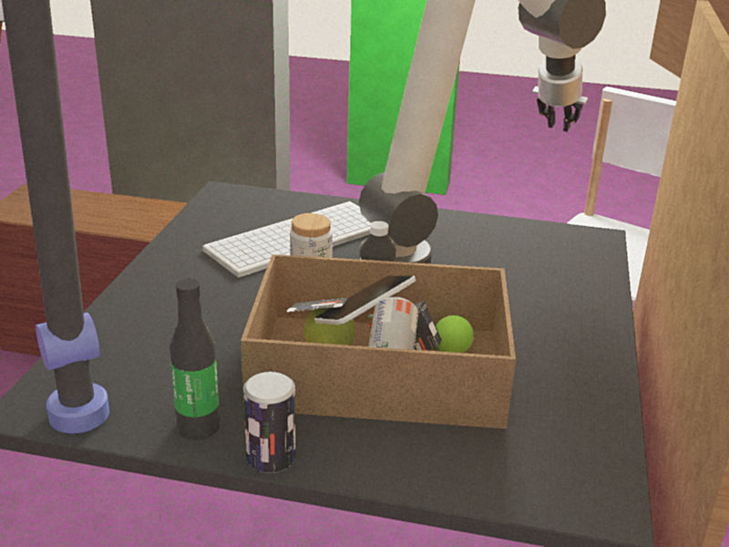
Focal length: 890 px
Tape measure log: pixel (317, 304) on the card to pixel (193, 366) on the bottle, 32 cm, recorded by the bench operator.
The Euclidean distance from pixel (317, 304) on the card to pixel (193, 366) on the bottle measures 32 cm.
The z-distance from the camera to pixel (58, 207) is 128 cm.
